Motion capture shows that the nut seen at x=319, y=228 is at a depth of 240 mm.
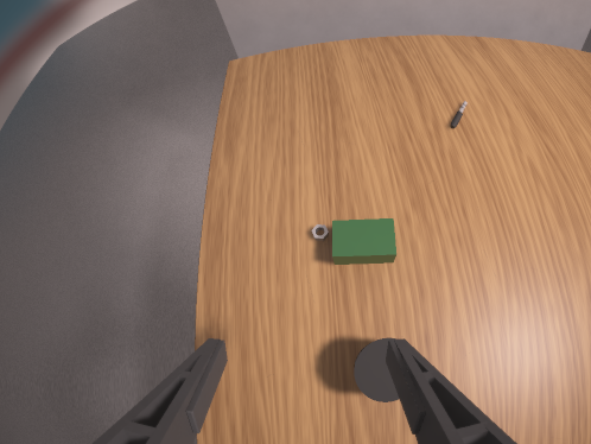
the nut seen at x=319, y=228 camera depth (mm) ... 240
